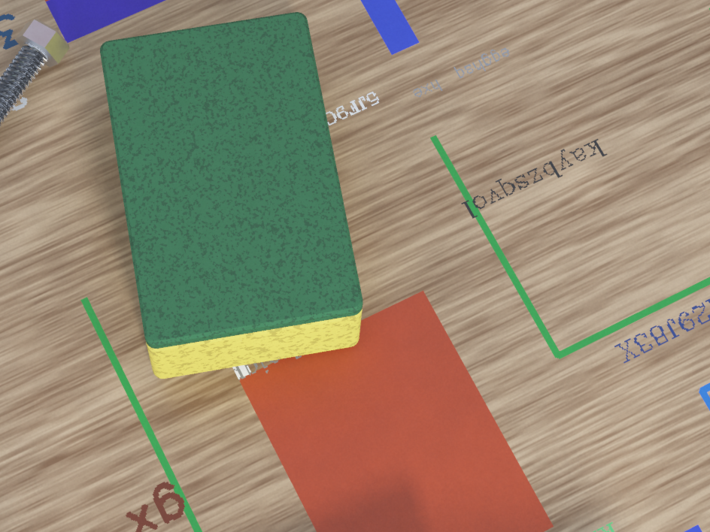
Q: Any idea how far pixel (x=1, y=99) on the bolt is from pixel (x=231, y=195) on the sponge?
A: Estimated: 9.6 centimeters.
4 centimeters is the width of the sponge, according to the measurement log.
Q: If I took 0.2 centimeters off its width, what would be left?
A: Going by the figure you gave, it's 3.8 centimeters.
